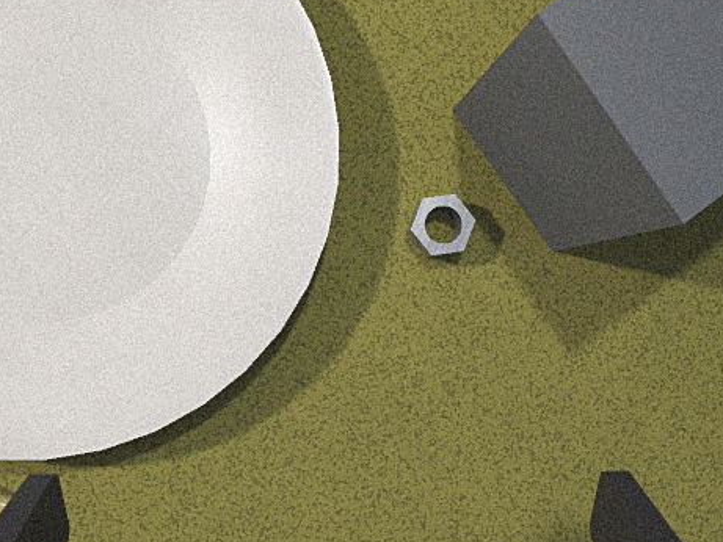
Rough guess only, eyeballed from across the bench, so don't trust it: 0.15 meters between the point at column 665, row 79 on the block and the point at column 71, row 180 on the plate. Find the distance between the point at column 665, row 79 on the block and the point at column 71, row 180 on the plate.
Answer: 0.178 meters
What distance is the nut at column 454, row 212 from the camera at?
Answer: 0.242 meters
